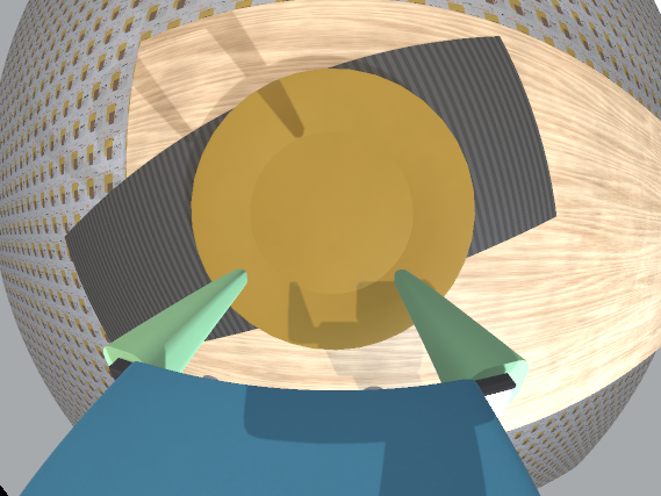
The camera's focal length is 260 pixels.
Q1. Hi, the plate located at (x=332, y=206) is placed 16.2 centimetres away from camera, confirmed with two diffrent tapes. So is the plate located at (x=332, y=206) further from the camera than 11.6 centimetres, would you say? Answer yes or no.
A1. Yes.

